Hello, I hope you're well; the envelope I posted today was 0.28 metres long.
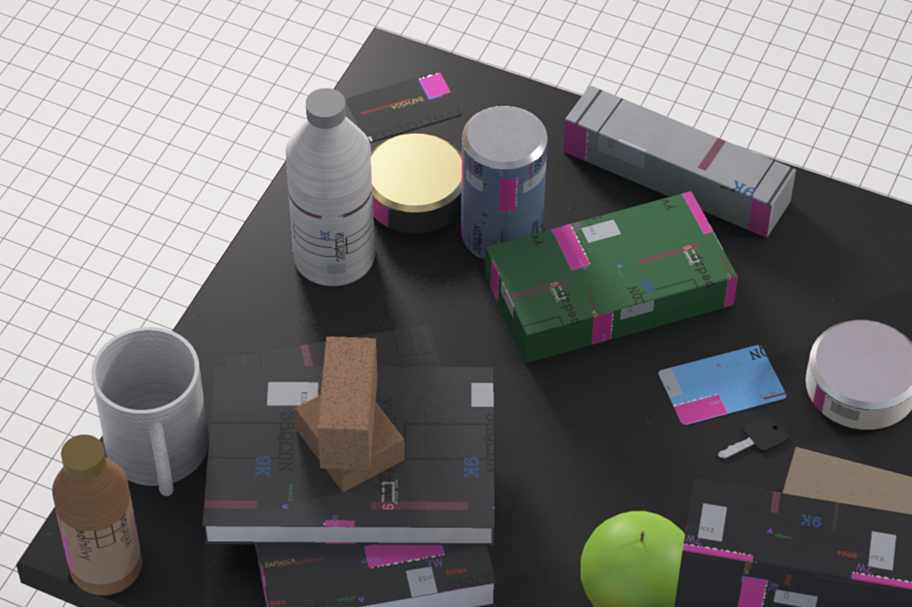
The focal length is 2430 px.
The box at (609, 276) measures 0.1 metres across.
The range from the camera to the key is 1.84 metres.
